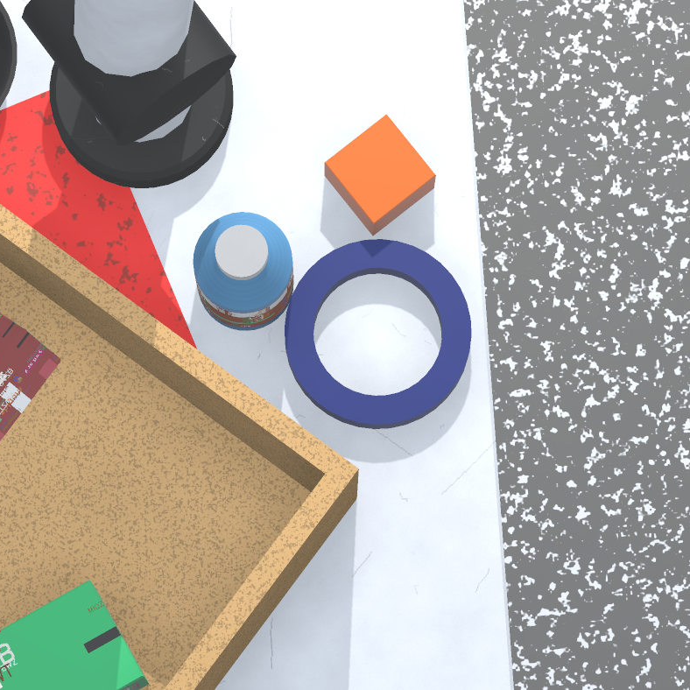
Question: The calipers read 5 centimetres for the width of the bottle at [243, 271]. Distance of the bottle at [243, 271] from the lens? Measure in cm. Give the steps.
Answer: Real size: about 5.0 cm (as stated)
Edges: (194, 271), (292, 271)
Apparent size = 292 - 194 = 98 px
Focal length: about 4400 px
Distance from the camera = focal length * real size / apparent size = 4400 * 5.0 / 98 = 224.5 cm
